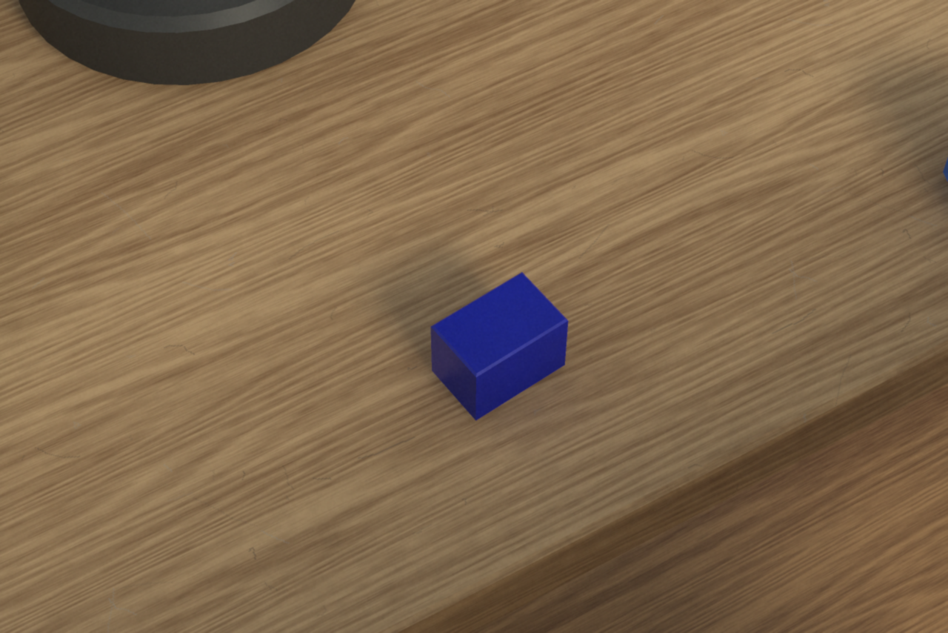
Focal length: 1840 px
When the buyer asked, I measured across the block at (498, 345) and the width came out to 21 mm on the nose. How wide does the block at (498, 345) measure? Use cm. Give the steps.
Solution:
Physical size ≈ 2.1 cm, as given
No estimate is needed, so the answer is 2.1 cm.
